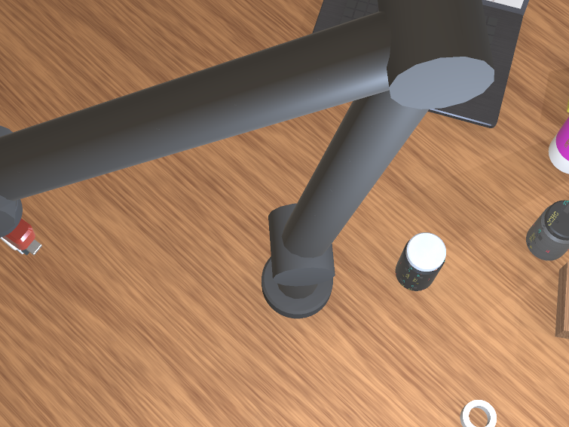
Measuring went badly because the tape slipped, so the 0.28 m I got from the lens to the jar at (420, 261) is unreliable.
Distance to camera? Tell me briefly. The depth at the jar at (420, 261) is 1.283 m.
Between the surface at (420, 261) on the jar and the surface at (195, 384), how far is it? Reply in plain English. Straight-line distance, the surface at (420, 261) on the jar to the surface at (195, 384): 0.388 m.
